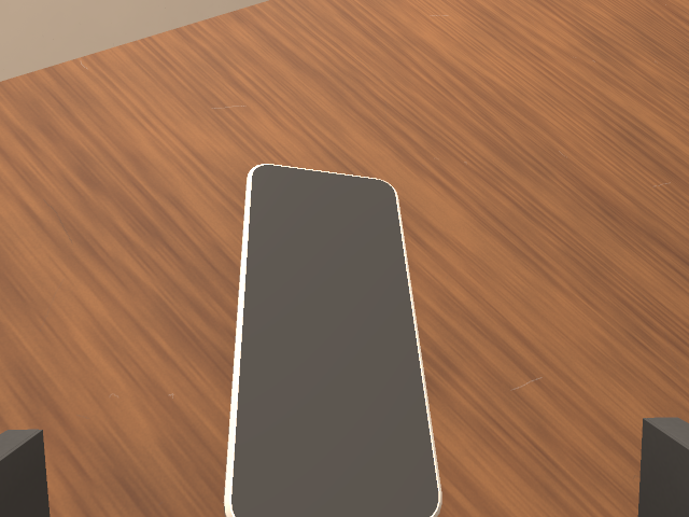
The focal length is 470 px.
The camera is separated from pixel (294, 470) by 0.151 m.
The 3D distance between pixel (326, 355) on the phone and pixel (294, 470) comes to 0.041 m.
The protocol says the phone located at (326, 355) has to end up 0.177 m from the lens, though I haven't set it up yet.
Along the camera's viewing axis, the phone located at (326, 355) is 0.174 m out.
